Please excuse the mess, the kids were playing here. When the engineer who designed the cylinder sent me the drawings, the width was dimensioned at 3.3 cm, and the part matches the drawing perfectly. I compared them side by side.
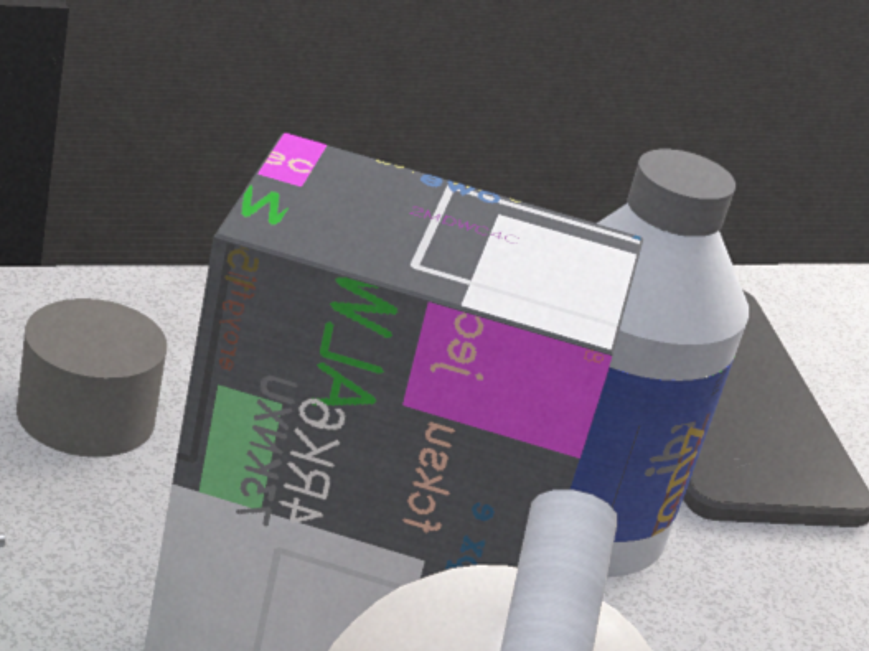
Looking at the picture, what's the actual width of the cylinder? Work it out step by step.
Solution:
Real span: about 3.3 cm (from the question)
So the width is 3.3 cm.
